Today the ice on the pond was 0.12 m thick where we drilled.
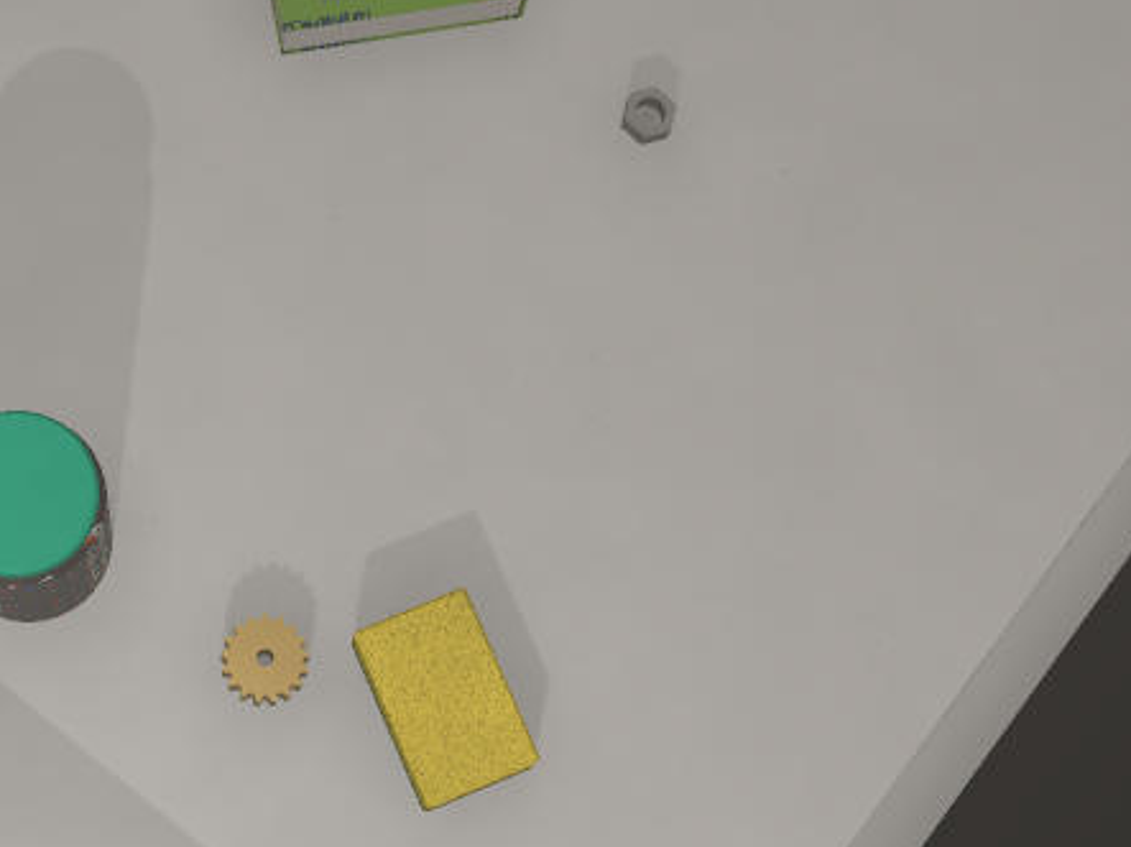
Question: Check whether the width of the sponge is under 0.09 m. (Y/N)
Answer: Y

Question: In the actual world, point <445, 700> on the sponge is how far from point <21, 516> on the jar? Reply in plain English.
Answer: Taking depth into account, point <445, 700> on the sponge and point <21, 516> on the jar are 0.24 m apart.

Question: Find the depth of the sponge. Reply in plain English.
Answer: The camera depth at the sponge is 1.38 m.

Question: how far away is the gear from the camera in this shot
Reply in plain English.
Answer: The distance between the lens and the gear is 1.4 m.

